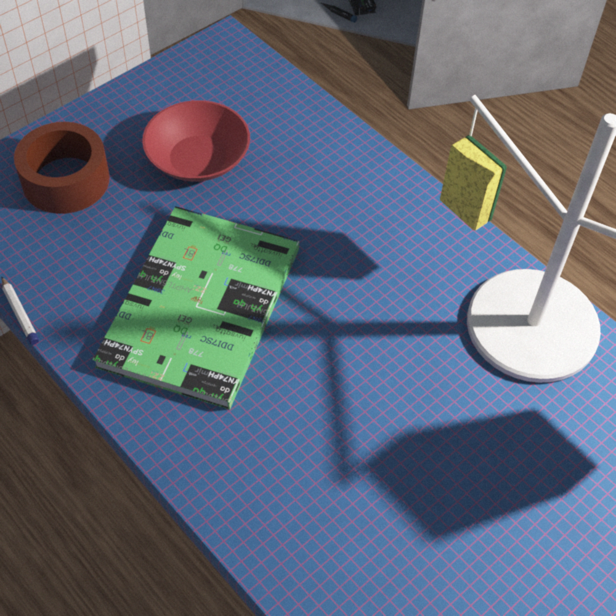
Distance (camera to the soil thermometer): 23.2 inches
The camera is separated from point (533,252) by 81.9 inches.
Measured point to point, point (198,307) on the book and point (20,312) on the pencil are 7.7 inches apart.
